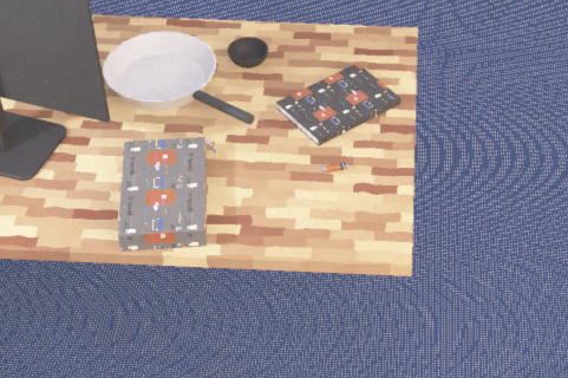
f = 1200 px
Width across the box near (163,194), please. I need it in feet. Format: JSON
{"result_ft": 0.5}
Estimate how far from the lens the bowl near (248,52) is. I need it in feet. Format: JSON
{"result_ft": 8.7}
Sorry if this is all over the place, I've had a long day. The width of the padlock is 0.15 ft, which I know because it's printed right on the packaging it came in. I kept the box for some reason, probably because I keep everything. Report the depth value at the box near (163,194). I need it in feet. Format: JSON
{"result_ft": 7.5}
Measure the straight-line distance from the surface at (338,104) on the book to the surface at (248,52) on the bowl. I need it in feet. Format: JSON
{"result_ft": 0.9}
